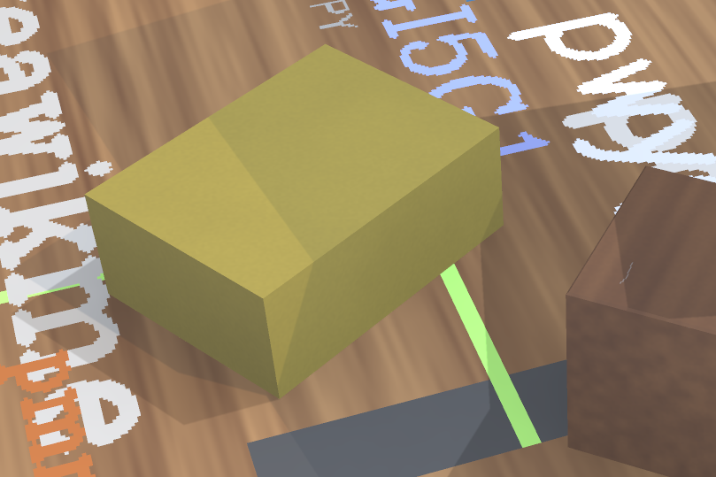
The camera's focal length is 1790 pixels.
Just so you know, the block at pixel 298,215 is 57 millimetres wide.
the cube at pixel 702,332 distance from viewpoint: 234 millimetres
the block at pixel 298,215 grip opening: 57 millimetres
